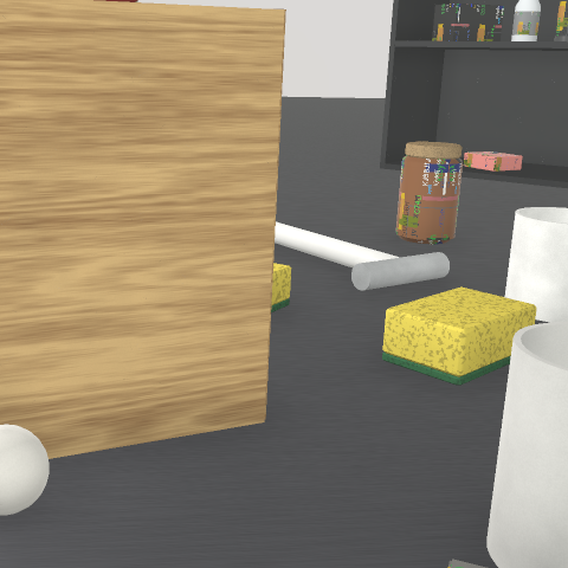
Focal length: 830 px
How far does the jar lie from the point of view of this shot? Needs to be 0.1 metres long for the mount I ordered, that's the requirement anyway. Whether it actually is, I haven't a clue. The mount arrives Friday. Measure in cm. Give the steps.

Actual size ≈ 12.1 cm
Edges: (425, 242), (434, 142)
Size in the image = √((434 − 425)² + (242 − 142)²) = 100 px
Distance = focal length × actual size ÷ size in the image = 830 × 12.1 ÷ 100 = 100.4 cm
